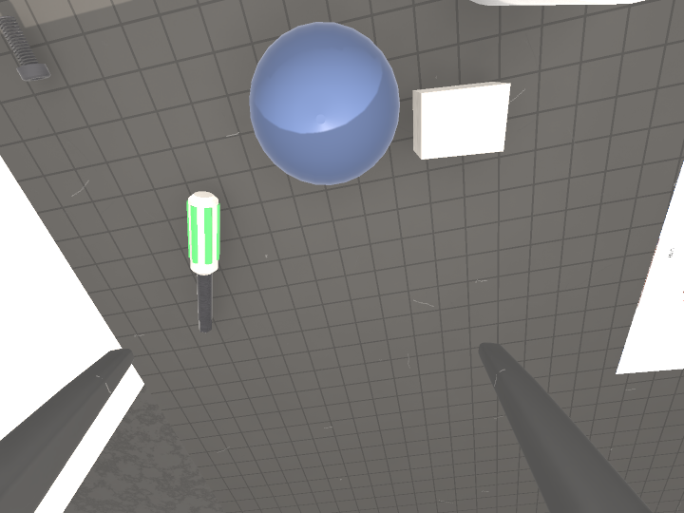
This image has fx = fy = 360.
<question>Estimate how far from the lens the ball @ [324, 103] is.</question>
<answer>0.13 metres</answer>
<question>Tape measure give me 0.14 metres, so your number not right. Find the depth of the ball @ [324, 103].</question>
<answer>0.14 metres</answer>
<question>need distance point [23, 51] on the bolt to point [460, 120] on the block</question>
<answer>0.231 metres</answer>
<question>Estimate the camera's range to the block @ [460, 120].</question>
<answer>0.185 metres</answer>
